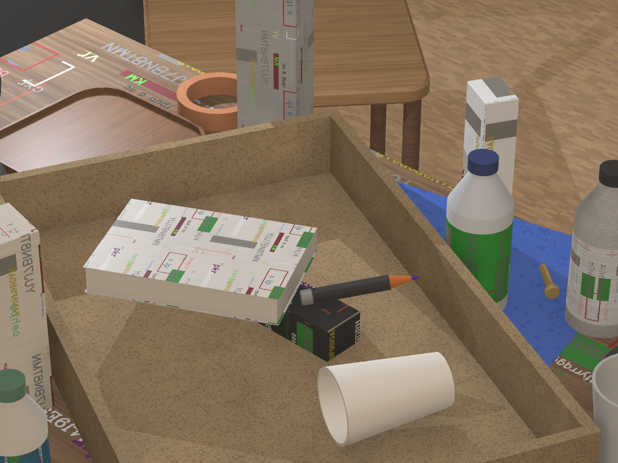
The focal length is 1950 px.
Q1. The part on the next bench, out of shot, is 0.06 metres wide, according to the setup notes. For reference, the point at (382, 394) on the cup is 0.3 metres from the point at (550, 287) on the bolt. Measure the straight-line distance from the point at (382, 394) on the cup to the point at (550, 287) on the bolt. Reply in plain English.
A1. It comes to 0.3 metres.

